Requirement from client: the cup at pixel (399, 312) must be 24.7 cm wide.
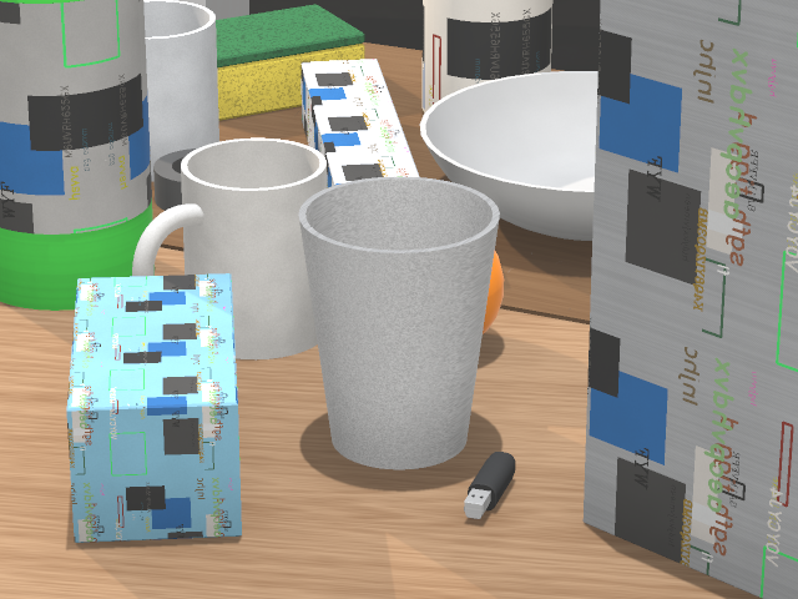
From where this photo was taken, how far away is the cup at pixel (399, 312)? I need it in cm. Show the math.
Actual size ~ 7.2 cm
Opposite edges: (317, 334), (485, 309)
Size in the image = sqrt((485 - 317)**2 + (334 - 309)**2) = 170 px
Focal length ~ 2560 px
Depth = focal length * actual size / size in the image = 2560 * 7.2 / 170 = 108.4 cm
